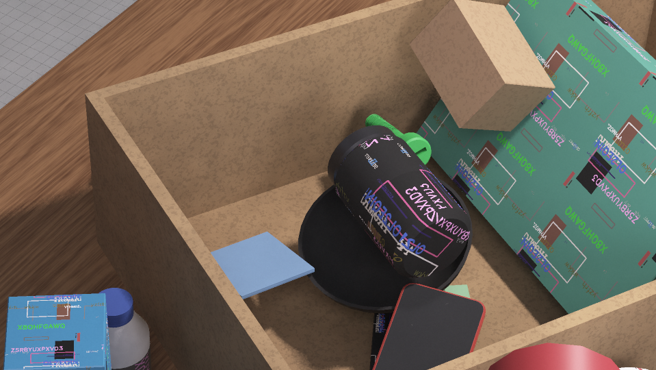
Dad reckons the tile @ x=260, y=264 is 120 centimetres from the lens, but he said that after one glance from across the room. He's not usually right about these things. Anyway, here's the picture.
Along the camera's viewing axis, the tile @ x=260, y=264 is 143.2 centimetres out.
